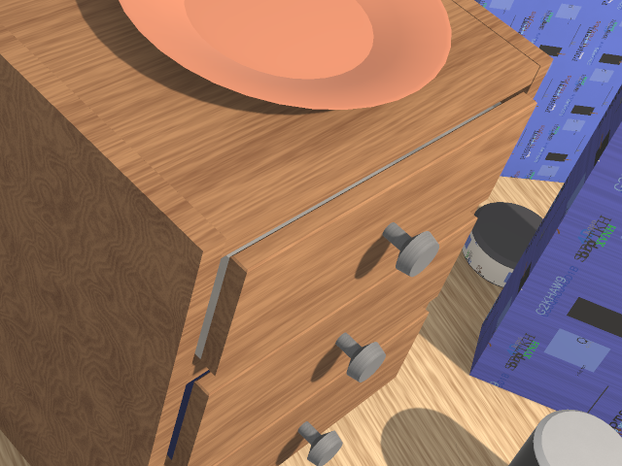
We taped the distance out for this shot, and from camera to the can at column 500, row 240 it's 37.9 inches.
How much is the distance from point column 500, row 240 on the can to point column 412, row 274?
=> 15.3 inches
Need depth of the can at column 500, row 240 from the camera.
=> 37.9 inches
